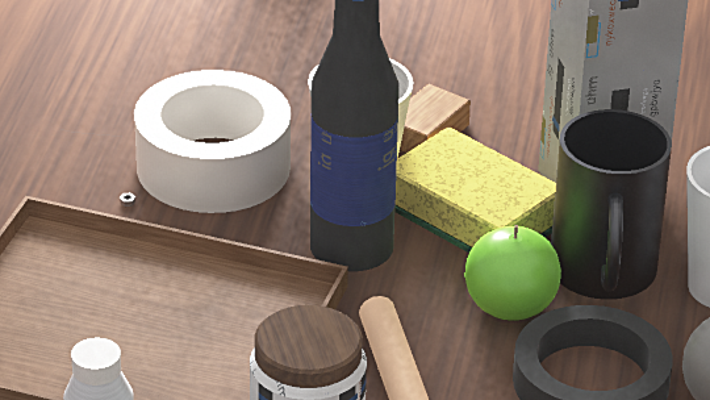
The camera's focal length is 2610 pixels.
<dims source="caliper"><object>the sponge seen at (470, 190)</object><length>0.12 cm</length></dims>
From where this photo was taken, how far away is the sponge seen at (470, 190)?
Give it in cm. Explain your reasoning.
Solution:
0.12 cm can't be right, so I'll go by the picture.
Physical span ≈ 12.2 cm
Edge pixels: (398, 158), (546, 235)
Span in the image = √((546 - 398)² + (235 - 158)²) = 167 px
Distance = focal length · physical span / span in the image = 2610 · 12.2 / 167 = 190.7 cm
